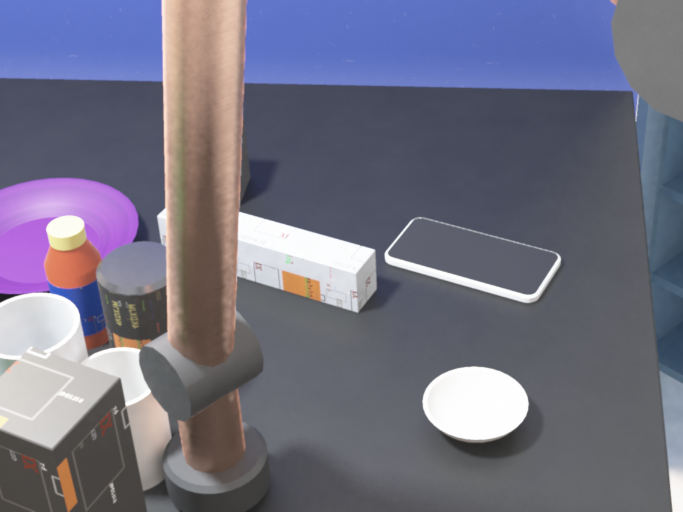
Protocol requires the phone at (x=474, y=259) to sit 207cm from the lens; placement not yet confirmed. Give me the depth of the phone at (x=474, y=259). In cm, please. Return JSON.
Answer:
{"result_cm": 119}
